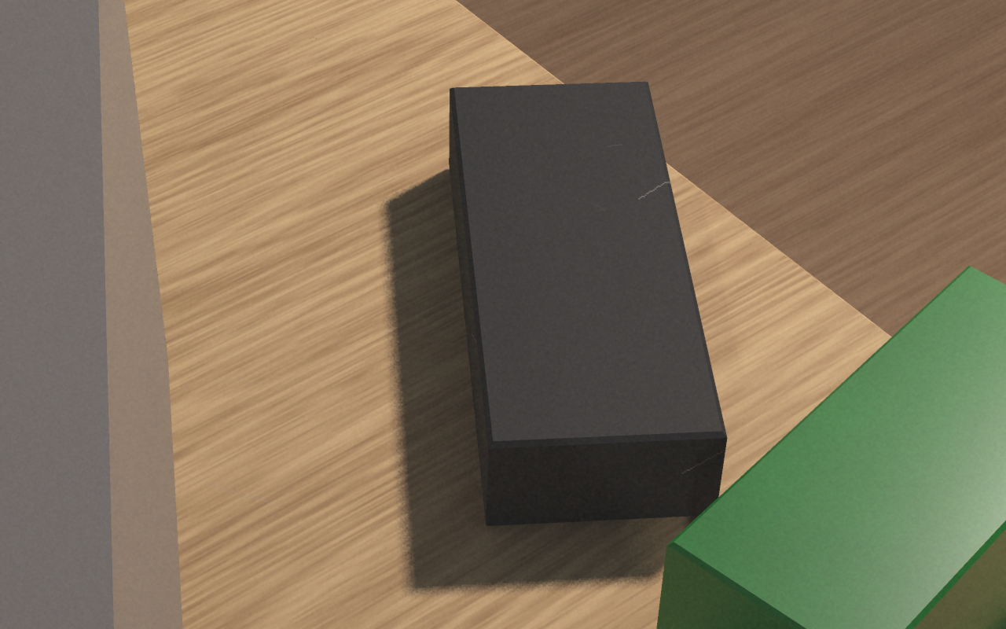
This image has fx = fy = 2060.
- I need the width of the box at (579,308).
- 3.9 centimeters
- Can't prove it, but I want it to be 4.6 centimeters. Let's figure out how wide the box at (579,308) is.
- 3.9 centimeters
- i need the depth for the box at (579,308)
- 34.8 centimeters
